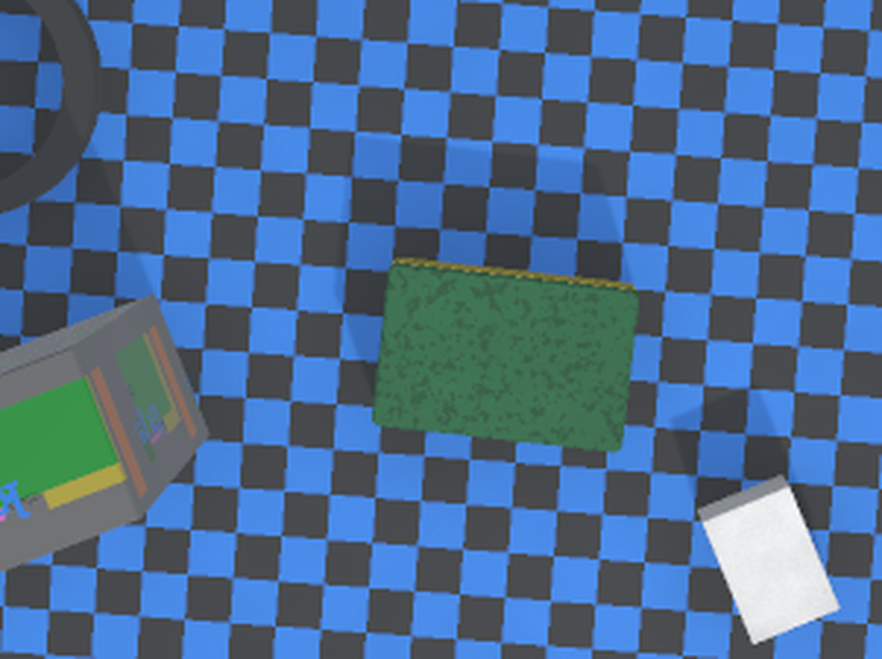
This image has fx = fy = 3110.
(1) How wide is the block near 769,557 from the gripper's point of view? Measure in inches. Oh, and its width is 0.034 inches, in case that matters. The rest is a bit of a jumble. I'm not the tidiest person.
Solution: I think there's been a mix-up: it looks like 1.2 inches, not 0.034 inches.
